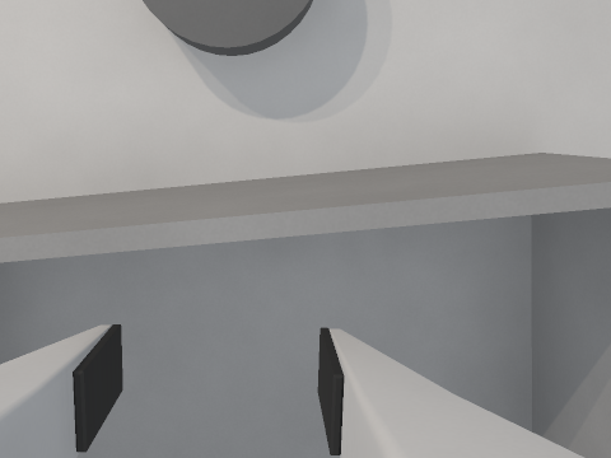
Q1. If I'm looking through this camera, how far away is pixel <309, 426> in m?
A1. 0.207 m

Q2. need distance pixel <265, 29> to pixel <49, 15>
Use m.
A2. 0.078 m

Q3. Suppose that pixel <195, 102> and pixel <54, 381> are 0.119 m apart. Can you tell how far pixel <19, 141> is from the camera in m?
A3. 0.179 m

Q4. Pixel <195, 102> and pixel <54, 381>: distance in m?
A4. 0.119 m

